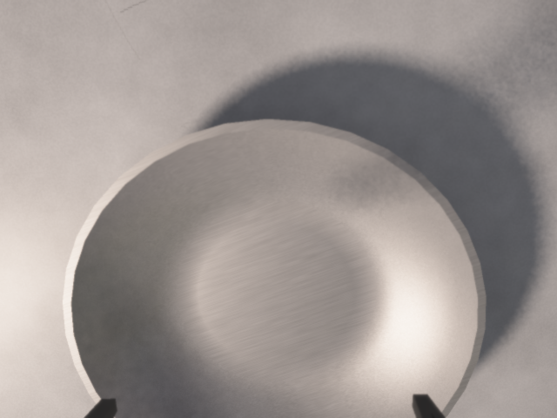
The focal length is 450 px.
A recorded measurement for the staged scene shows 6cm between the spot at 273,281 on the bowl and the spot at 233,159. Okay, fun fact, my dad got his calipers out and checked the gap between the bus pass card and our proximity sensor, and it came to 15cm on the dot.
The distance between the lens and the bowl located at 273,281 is 20cm.
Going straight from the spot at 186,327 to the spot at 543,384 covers 17cm.
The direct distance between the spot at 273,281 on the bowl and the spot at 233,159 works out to 6cm.
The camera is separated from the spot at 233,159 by 17cm.
